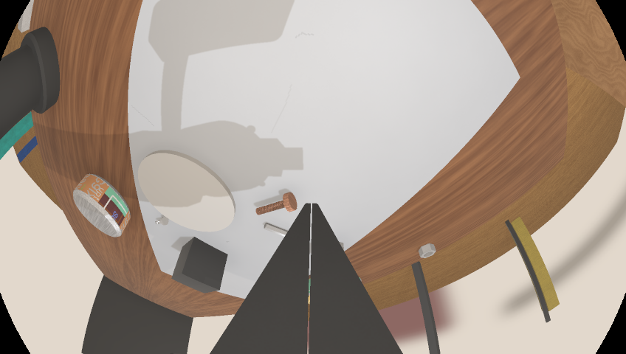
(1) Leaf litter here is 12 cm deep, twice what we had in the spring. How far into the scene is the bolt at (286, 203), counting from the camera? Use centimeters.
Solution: In camera coordinates, the bolt at (286, 203) has a depth of 14.7cm.
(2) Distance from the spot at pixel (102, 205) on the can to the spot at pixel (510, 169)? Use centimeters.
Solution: The direct distance between the spot at pixel (102, 205) on the can and the spot at pixel (510, 169) works out to 42.6cm.
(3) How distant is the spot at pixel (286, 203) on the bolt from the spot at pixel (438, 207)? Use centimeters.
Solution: Measured in 3D, the distance from the spot at pixel (286, 203) on the bolt to the spot at pixel (438, 207) is 14.4cm.
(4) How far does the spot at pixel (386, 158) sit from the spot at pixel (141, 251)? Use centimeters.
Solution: As the crow flies, the spot at pixel (141, 251) to the spot at pixel (386, 158) is 41.1cm.
